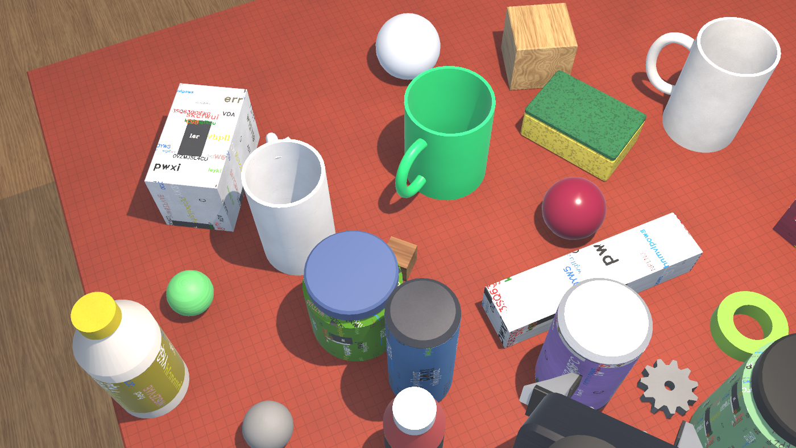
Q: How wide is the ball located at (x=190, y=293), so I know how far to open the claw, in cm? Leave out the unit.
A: 3.9
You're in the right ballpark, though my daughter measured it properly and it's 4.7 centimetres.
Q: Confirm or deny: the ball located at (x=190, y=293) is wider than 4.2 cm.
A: Yep
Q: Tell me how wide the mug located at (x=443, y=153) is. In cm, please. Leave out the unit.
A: 9.2
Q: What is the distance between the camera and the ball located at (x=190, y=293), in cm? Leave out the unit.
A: 78.1
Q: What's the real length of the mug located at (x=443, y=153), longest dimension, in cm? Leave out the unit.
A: 15
